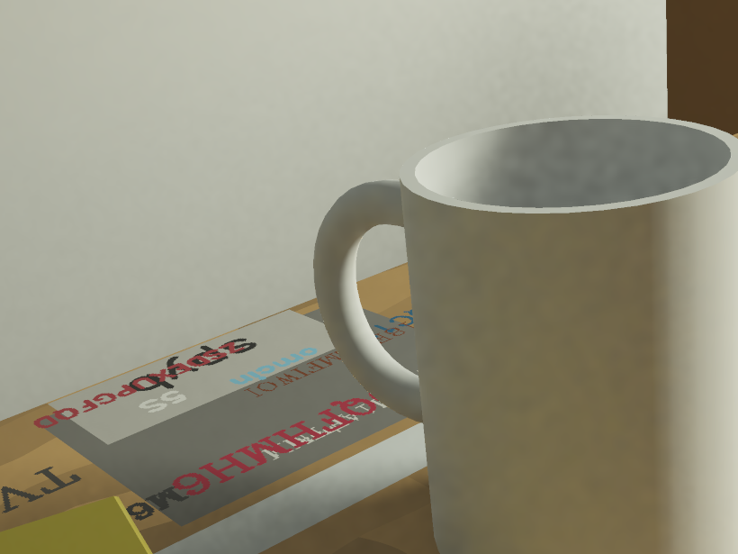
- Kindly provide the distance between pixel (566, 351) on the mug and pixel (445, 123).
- The distance is about 47.6 cm.
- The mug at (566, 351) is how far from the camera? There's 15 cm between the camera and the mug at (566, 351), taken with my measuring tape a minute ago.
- No need to estimate: it's 15 cm.
